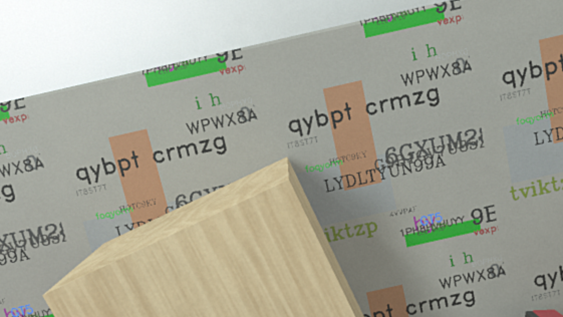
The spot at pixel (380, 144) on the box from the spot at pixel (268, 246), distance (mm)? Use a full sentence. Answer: Going straight from the spot at pixel (380, 144) on the box to the spot at pixel (268, 246) covers 44 mm.
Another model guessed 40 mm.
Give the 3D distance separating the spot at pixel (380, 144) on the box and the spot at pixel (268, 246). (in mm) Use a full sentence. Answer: A straight line from the spot at pixel (380, 144) on the box to the spot at pixel (268, 246) would be 44 mm long.
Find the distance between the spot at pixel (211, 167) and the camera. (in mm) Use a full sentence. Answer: Seen from the camera, the spot at pixel (211, 167) lies at a depth of 116 mm.
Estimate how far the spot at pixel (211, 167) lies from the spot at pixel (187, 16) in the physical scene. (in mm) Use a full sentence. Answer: As the crow flies, the spot at pixel (187, 16) to the spot at pixel (211, 167) is 72 mm.
